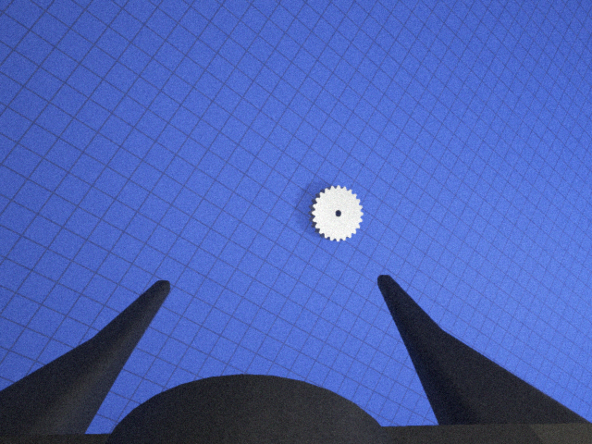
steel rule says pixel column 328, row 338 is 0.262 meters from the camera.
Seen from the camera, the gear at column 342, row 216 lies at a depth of 0.255 meters.
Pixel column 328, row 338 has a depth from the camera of 0.262 meters.
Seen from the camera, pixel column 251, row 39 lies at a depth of 0.241 meters.
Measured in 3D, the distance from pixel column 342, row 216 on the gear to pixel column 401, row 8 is 0.178 meters.
